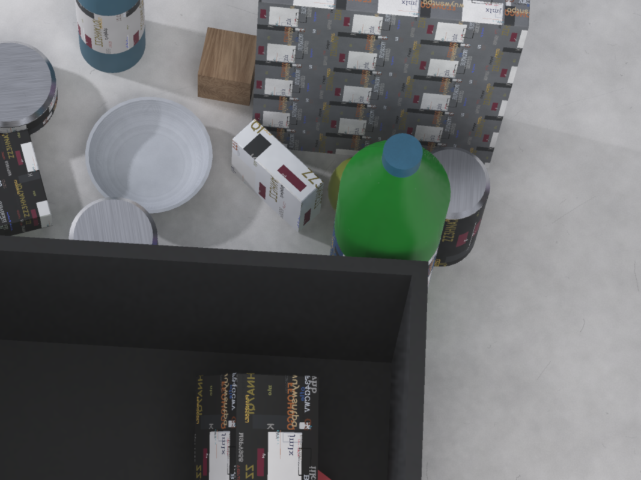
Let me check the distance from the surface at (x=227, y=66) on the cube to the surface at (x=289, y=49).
About 0.18 meters
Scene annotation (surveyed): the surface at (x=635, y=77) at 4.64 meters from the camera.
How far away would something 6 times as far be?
27.84 meters
